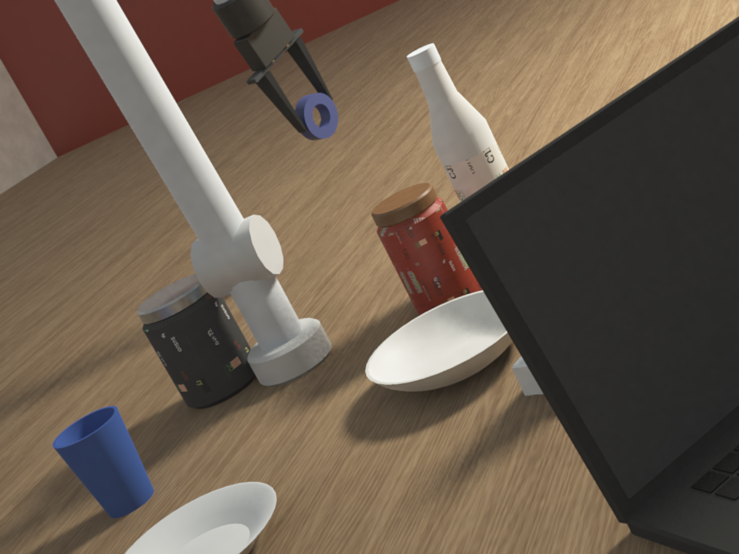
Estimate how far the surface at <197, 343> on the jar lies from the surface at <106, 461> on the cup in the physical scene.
7.6 in.
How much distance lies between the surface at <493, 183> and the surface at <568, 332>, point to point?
3.8 in.
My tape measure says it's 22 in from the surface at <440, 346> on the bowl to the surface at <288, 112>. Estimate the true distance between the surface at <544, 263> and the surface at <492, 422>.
10.1 in.
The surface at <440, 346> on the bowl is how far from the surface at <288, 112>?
22 in.
